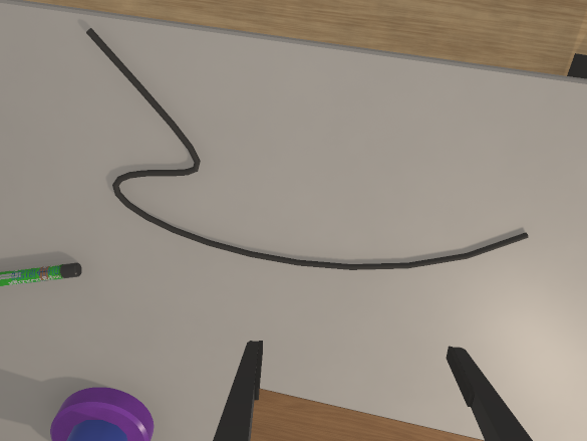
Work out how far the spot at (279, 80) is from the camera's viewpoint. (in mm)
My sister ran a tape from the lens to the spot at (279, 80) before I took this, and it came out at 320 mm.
320 mm from the camera.
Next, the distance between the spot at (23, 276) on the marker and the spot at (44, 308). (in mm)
Straight line: 40 mm.
